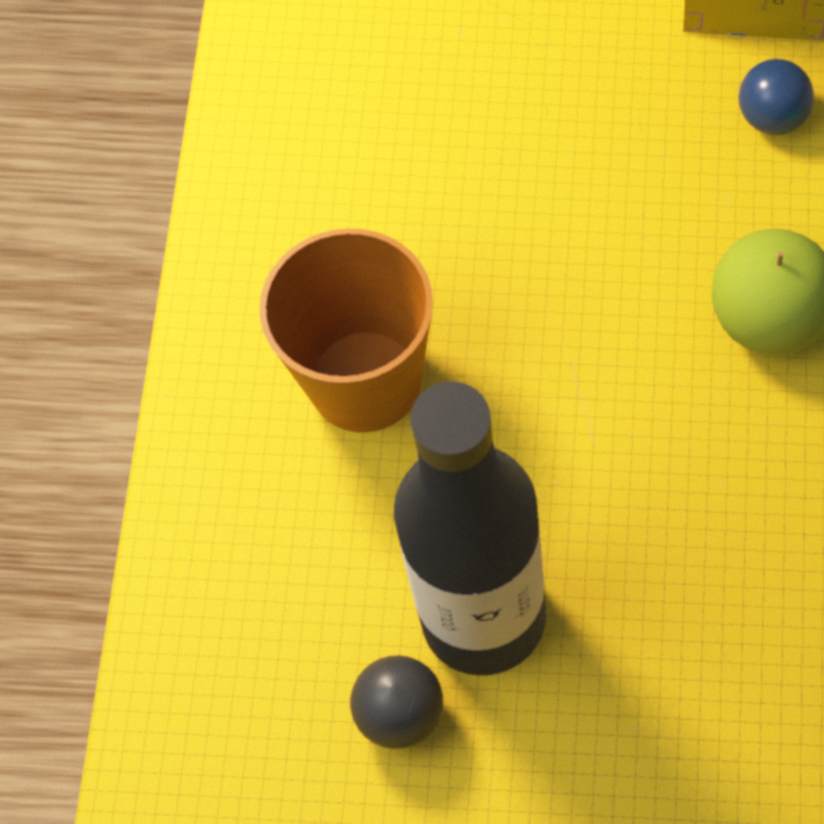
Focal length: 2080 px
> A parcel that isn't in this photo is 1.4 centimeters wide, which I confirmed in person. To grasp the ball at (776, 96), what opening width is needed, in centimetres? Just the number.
3.9
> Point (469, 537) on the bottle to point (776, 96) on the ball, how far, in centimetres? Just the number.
34.5
